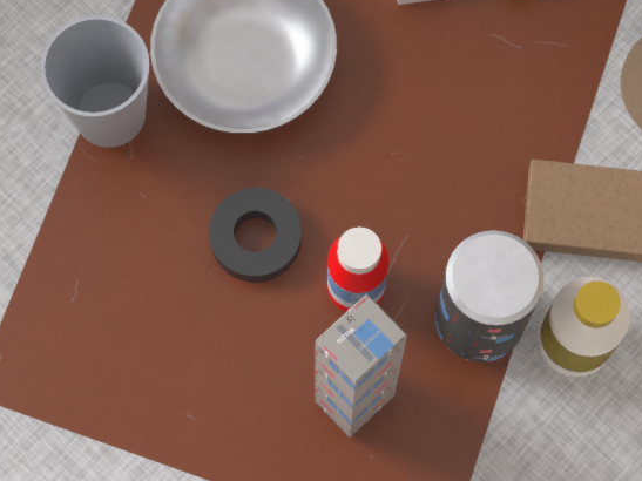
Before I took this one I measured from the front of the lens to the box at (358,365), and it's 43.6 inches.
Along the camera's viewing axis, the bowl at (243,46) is 54 inches out.
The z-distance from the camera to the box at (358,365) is 43.6 inches.
